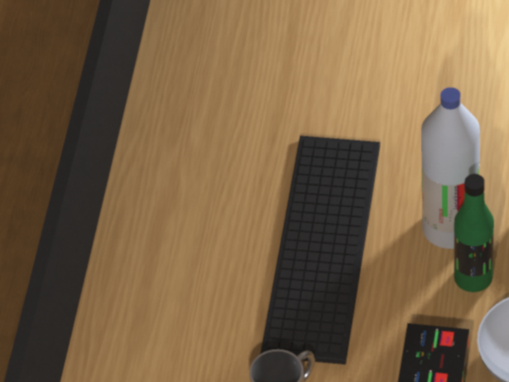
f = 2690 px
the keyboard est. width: 0.13 meters
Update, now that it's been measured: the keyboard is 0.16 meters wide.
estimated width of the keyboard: 0.16 meters
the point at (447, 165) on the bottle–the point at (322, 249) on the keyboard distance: 0.33 meters
